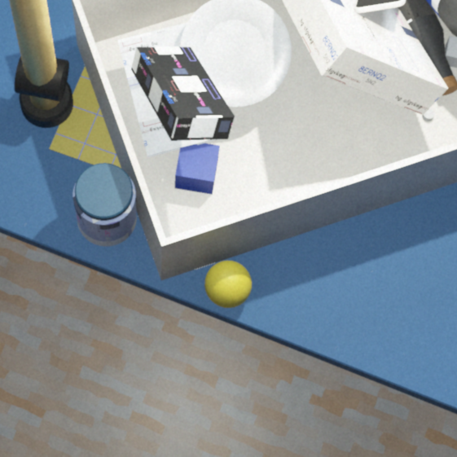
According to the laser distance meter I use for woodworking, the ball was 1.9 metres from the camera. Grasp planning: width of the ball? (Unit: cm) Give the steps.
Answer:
Distance from the camera = 190.0 cm (given)
Edge pixels: (204, 284), (251, 284)
Size in the image = 251 - 204 = 47 px
Focal length ≈ 1340 px
Real size = distance from the camera · size in the image / focal length = 190.0 · 47 / 1340 = 6.7 cm
